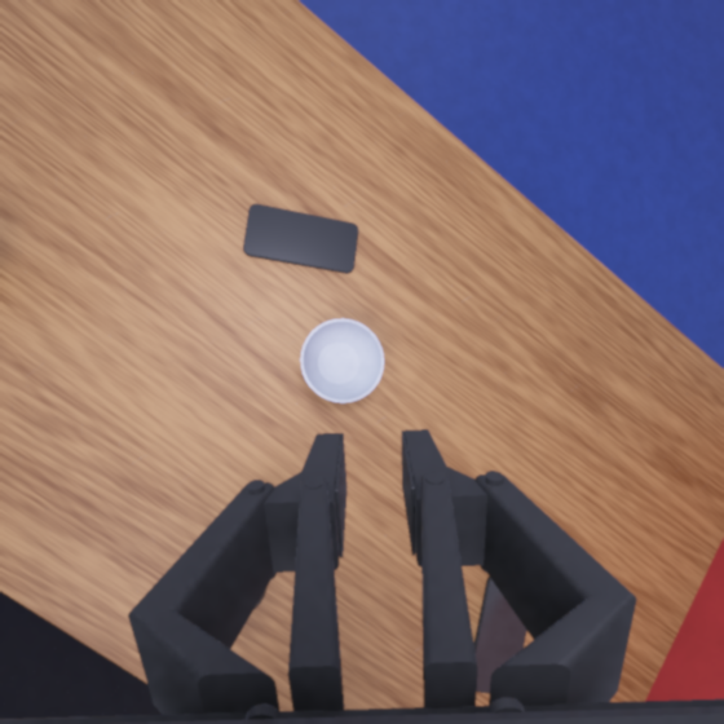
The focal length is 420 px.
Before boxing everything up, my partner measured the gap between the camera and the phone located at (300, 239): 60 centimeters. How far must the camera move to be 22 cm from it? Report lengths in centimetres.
38
